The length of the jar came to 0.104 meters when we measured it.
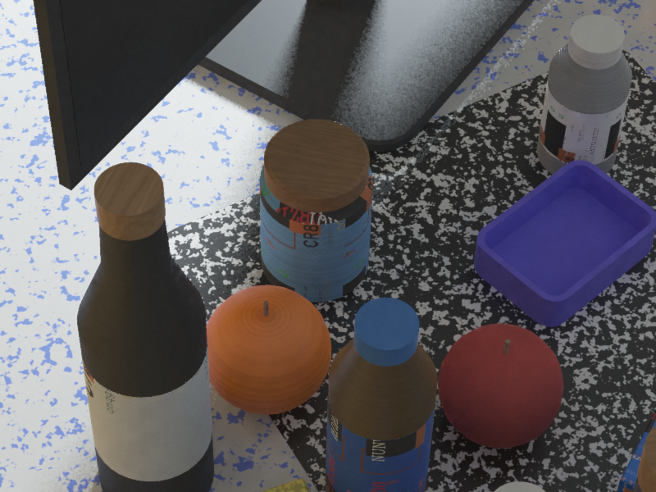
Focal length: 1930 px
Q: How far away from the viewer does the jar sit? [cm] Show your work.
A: Actual size ≈ 10.4 cm (as stated)
Opposite edges: (316, 119), (316, 301)
Apparent size = 301 - 119 = 182 px
Depth = focal length * actual size / apparent size = 1930 * 10.4 / 182 = 110.3 cm
